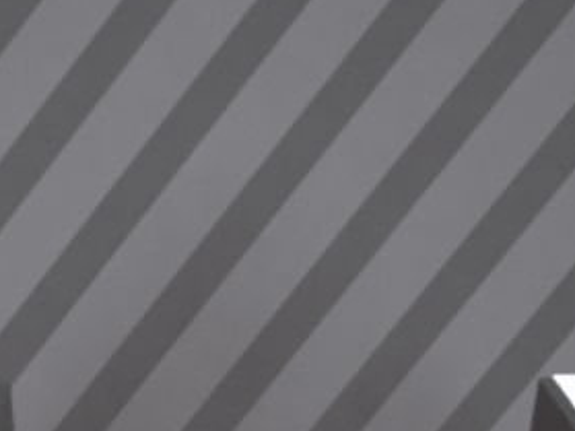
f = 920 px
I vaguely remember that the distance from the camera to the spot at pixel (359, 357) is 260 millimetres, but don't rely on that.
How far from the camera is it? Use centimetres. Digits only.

23.2

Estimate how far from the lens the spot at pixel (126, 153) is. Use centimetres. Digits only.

21.9

